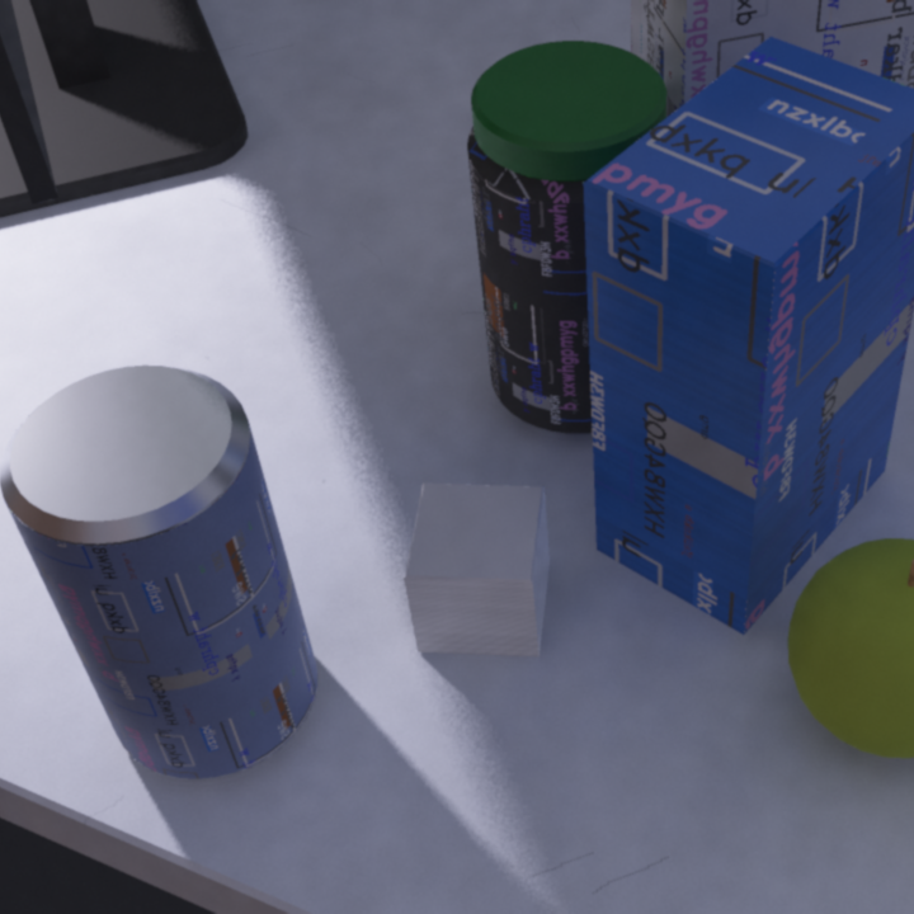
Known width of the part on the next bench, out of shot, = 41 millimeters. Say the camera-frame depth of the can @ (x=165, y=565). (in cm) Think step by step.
Physical size ~ 6.4 cm
Opposite edges: (62, 623), (275, 521)
Size in pixels = sqrt((275 - 62)**2 + (623 - 521)**2) = 236 px
Focal length ~ 1450 px
Distance = focal length * physical size / size in pixels = 1450 * 6.4 / 236 = 39.3 cm
